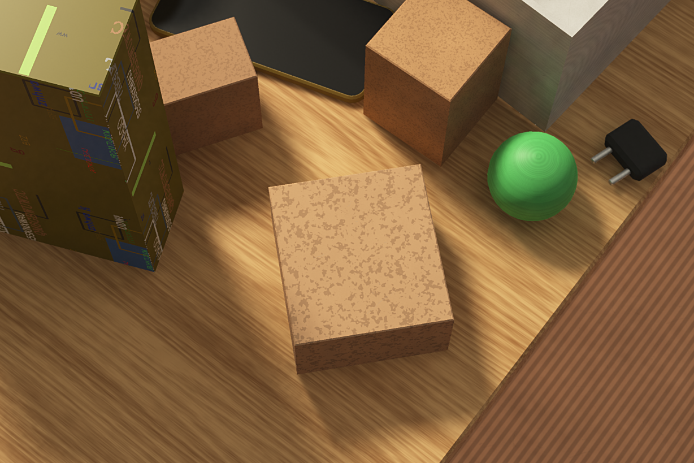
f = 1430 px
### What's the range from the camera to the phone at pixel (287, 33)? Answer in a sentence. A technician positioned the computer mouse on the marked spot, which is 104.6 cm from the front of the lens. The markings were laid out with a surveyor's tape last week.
Along the camera's viewing axis, the phone at pixel (287, 33) is 96.6 cm out.

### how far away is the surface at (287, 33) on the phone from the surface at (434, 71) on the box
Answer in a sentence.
Between the surface at (434, 71) on the box and the surface at (287, 33) on the phone, the distance is 14.5 cm.

